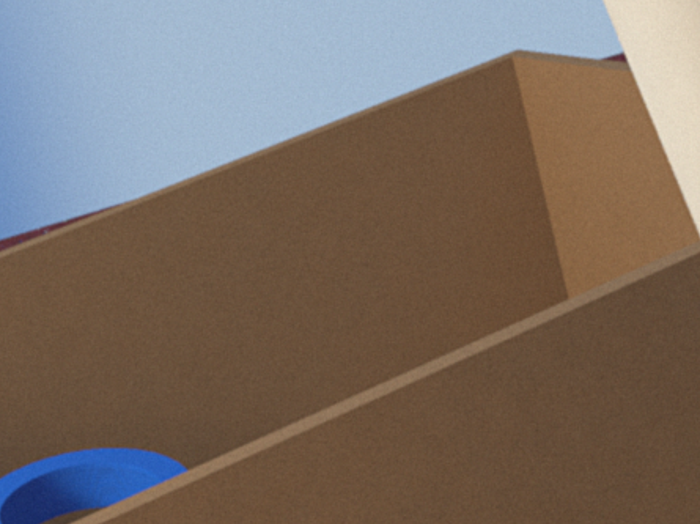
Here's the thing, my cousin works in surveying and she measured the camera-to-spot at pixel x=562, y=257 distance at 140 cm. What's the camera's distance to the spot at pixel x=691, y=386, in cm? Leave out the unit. 95.7
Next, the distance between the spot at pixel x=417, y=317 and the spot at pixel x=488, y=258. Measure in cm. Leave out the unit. 6
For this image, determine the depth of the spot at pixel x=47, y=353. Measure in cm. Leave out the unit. 124.3
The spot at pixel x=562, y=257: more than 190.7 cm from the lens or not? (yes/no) No.
